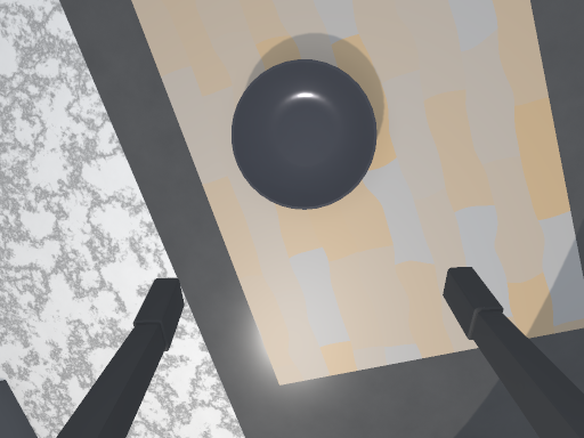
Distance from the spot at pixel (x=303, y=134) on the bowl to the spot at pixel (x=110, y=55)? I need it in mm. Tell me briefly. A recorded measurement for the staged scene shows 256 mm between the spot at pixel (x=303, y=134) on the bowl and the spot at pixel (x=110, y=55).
It comes to 256 mm.
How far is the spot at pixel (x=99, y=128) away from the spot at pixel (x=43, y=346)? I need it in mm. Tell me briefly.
It comes to 834 mm.
